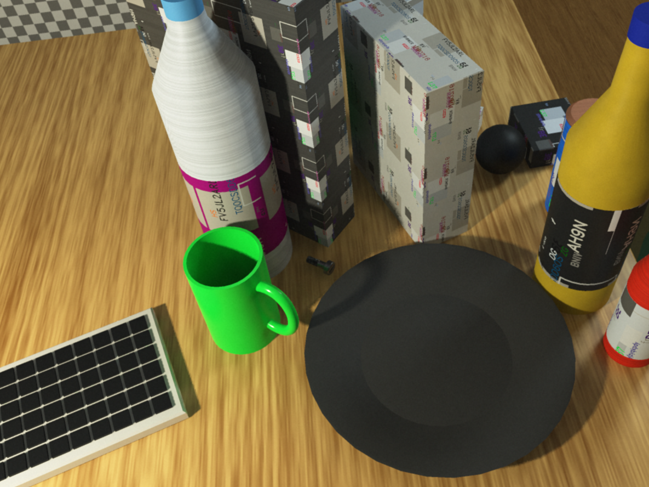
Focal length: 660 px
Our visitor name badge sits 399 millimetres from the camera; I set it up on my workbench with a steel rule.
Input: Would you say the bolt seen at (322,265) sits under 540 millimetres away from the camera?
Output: Nope.
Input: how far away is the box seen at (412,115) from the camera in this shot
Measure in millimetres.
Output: Around 594 millimetres.
